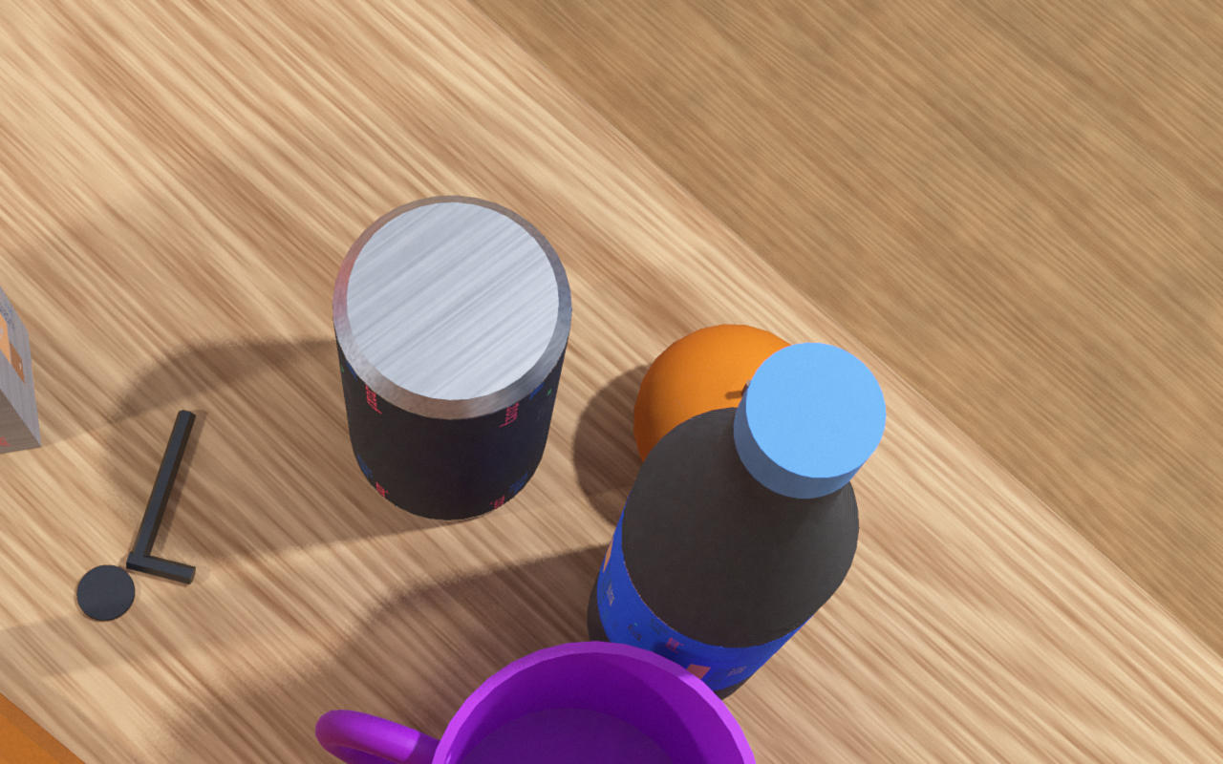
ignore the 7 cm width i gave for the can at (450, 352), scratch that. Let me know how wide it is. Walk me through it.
Distance from the camera ≈ 50.8 cm
Endpoints: (341, 373), (566, 341)
Size in the image = √((566 - 341)² + (373 - 341)²) = 227 px
Focal length ≈ 1840 px
True size = distance from the camera · size in the image / focal length = 50.8 · 227 / 1840 = 6.3 cm
